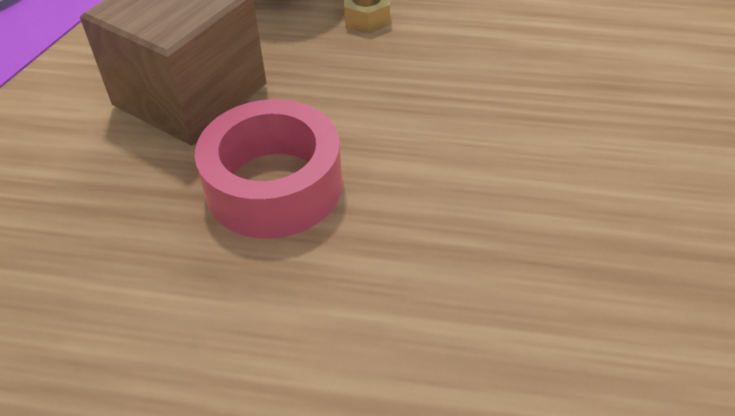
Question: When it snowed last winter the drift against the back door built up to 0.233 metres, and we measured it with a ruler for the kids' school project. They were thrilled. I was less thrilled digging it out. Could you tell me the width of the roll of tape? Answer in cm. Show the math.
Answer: Distance ≈ 23.7 cm
Opposite edges: (199, 174), (340, 163)
Span in pixels = √((340 - 199)² + (174 - 163)²) = 141 px
Focal length ≈ 740 px
Actual span = distance · span in pixels / focal length = 23.7 · 141 / 740 = 4.5 cm
